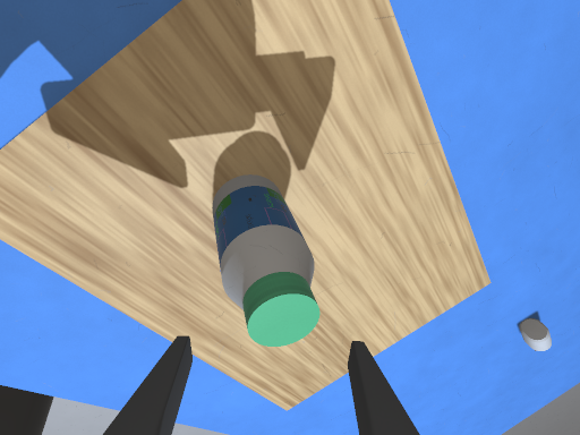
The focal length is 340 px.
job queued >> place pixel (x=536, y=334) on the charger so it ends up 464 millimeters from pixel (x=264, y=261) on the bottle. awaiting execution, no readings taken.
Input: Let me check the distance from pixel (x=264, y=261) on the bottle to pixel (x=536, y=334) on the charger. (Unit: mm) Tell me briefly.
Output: About 366 millimeters apart.
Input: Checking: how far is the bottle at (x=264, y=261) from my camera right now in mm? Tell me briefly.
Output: About 143 millimeters.
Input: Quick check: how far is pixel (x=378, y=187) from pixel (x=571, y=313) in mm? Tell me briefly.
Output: Around 345 millimeters.
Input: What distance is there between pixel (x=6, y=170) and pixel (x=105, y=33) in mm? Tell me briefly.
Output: The distance is about 84 millimeters.
